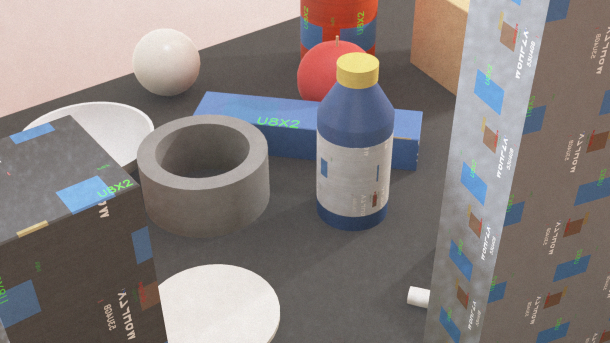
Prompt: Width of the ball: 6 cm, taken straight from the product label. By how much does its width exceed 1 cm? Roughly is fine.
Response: 5 cm.

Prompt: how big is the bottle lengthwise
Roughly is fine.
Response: Around 13 cm.

